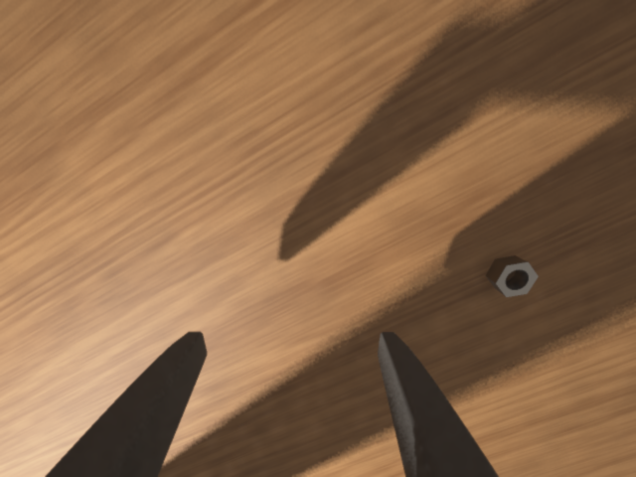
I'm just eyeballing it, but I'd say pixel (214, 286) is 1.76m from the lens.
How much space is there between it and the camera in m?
About 0.16m

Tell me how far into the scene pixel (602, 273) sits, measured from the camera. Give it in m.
About 0.15m

